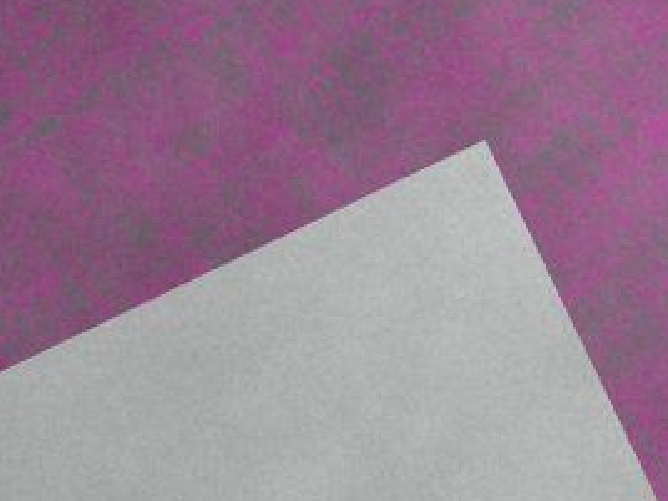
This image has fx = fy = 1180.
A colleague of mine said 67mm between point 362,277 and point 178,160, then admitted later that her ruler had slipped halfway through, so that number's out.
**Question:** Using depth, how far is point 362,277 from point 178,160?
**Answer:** ~75mm

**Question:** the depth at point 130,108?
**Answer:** That's 396mm.

